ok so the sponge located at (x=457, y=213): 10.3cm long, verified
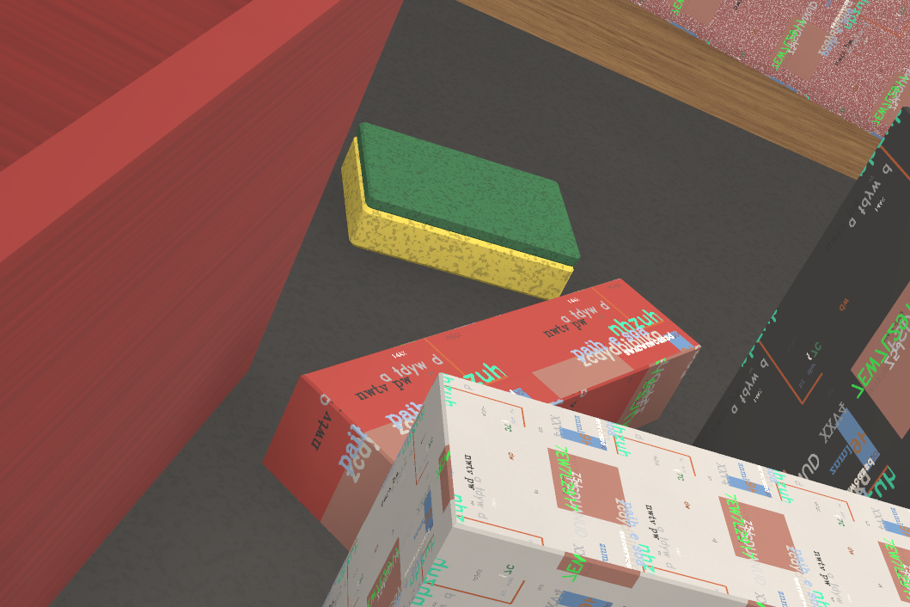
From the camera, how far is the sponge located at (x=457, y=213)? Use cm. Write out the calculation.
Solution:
True span = 10.3 cm, as given
Endpoints: (342, 178), (578, 252)
Span in pixels = sqrt((578 - 342)^2 + (252 - 178)^2) = 247 px
Focal length: about 1630 px
Distance from the camera = focal length * true span / span in pixels = 1630 * 10.3 / 247 = 68.0 cm
